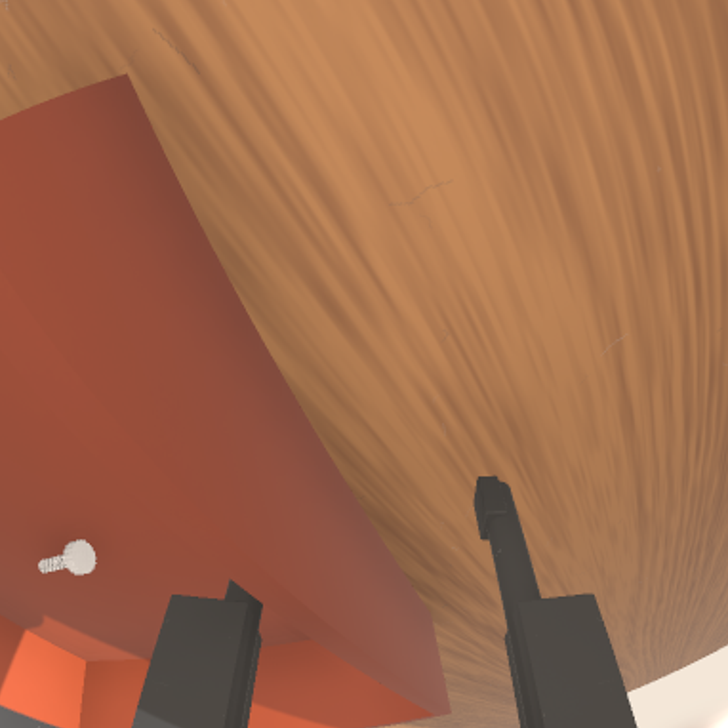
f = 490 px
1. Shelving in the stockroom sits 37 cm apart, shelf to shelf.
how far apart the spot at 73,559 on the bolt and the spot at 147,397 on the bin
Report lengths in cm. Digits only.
15
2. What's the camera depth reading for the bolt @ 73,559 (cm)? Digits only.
16.2
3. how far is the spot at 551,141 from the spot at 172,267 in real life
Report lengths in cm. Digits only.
8.6
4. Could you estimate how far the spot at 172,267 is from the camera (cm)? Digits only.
8.4
